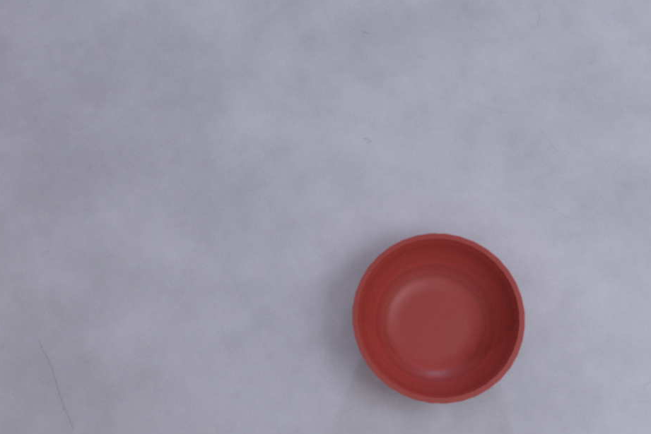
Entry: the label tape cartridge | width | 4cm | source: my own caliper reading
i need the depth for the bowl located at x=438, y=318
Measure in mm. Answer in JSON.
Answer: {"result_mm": 603}
